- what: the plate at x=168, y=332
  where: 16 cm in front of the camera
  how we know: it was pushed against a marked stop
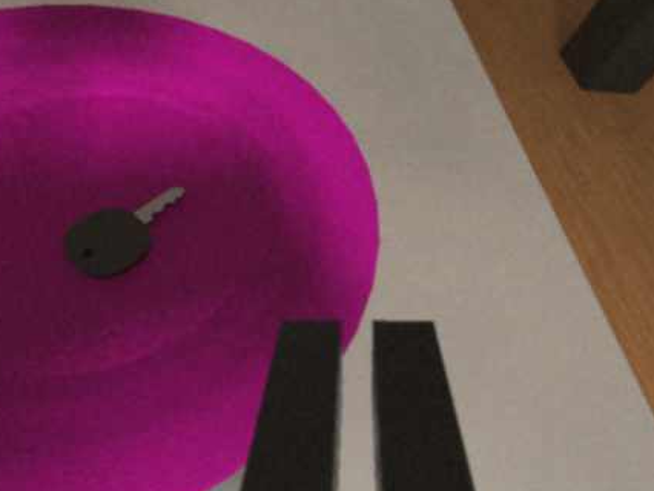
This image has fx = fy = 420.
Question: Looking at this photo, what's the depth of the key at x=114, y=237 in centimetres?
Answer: 17.1 cm

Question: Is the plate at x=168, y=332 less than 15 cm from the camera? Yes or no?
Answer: no

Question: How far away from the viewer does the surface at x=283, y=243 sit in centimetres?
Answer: 18.3 cm

